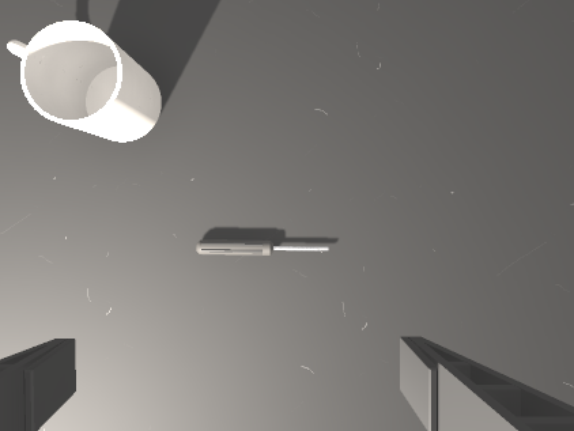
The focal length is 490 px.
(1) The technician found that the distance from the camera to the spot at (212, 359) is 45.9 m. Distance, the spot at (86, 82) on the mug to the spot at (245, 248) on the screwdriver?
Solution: Straight line: 21 centimetres.
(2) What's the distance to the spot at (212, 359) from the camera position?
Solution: It looks closer to 45.9 centimetres, so I'd double-check that 45.9 m.
